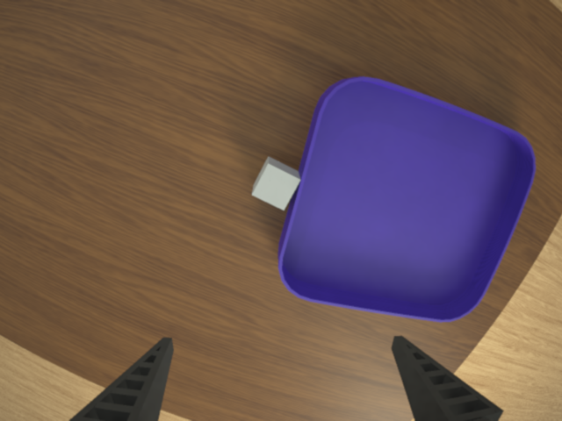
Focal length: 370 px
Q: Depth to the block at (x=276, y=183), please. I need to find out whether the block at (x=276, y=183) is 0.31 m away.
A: around 0.38 m
